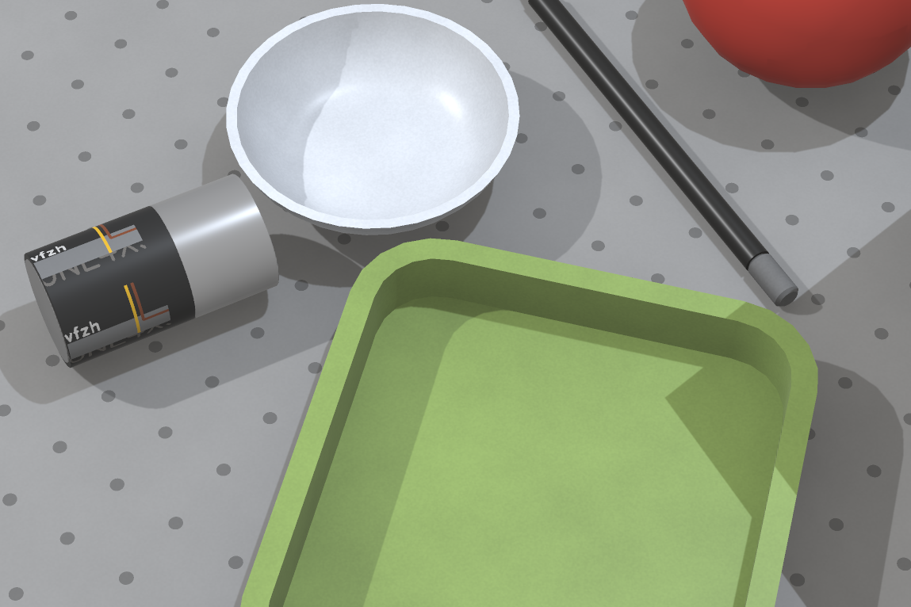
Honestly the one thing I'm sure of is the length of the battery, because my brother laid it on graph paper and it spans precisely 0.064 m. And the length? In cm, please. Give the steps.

Real span = 6.4 cm, as given
Answer: 6.4 cm
